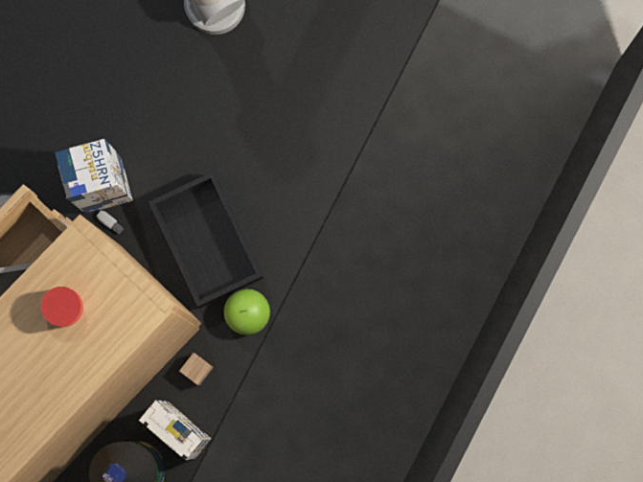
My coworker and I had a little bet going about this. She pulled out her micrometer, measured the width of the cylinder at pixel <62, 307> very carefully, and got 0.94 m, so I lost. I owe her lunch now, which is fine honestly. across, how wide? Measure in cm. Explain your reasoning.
0.94 m can't be right, so I'll go by the picture.
Distance from the camera: about 263.1 cm
Opposite edges: (41, 306), (82, 306)
Span in the image = 82 - 41 = 41 px
Focal length: about 2050 px
Actual span = distance from the camera * span in the image / focal length = 263.1 * 41 / 2050 = 5.3 cm
